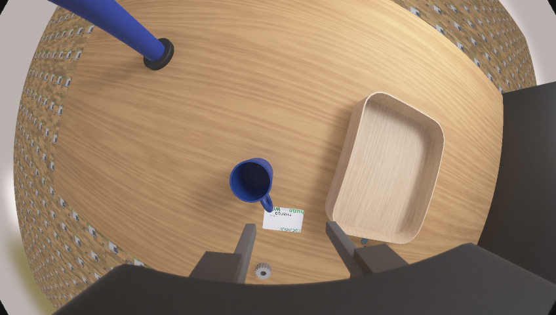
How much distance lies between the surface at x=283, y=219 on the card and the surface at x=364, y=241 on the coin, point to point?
0.211 metres
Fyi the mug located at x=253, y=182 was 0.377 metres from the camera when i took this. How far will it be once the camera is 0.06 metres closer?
0.317 metres
